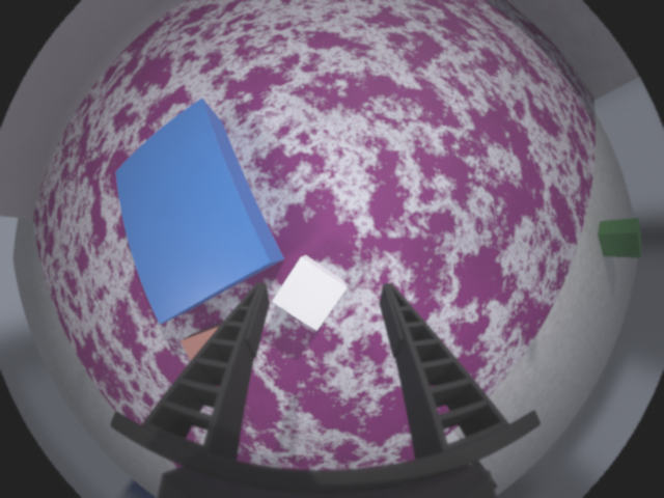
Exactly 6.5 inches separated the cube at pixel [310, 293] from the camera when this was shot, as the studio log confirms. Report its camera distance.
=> From what you told me, 6.5 inches.
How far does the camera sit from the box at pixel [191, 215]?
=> 6 inches.
